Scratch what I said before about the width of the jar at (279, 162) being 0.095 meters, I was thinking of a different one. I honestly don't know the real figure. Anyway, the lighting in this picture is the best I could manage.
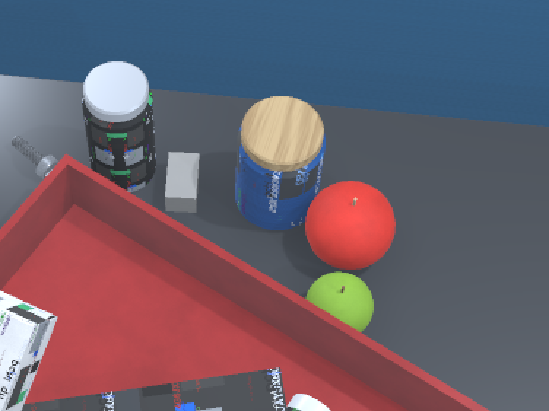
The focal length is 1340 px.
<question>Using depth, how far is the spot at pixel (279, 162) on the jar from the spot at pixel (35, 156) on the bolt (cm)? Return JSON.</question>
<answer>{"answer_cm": 25.7}</answer>
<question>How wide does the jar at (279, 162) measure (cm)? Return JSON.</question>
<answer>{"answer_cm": 7.4}</answer>
